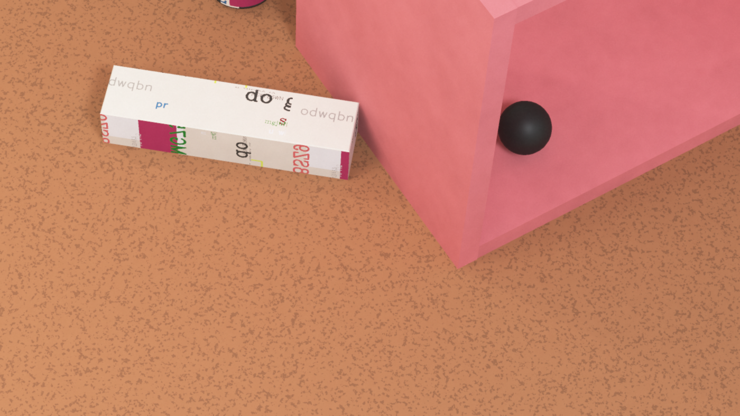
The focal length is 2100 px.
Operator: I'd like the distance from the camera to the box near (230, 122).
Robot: 1.53 m
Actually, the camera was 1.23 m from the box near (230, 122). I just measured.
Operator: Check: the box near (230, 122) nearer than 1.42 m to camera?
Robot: Yes
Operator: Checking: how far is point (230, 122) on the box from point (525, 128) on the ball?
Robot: 0.17 m
